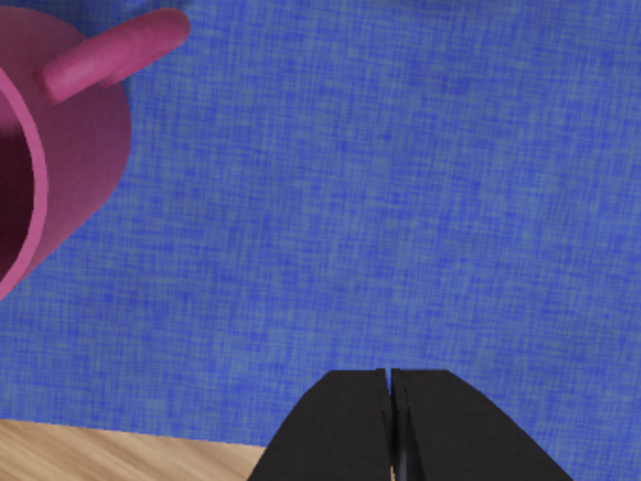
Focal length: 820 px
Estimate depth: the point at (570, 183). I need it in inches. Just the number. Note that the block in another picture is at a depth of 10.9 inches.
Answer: 11.6
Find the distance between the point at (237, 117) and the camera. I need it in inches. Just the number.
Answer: 11.3
